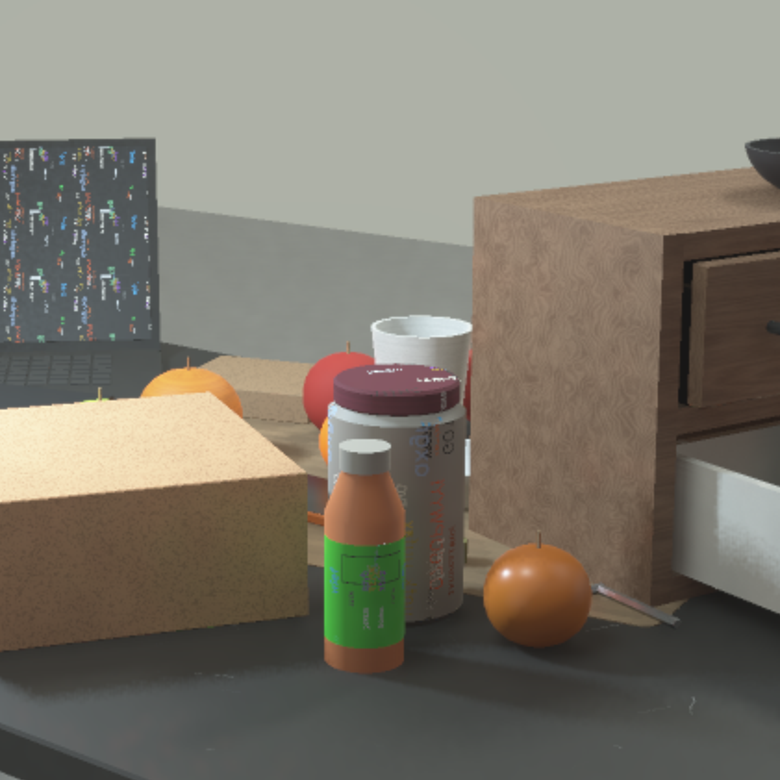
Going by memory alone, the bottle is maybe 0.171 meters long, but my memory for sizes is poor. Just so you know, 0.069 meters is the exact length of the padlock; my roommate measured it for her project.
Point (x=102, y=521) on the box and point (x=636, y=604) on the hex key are 0.335 meters apart.
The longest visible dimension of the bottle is 0.134 meters.
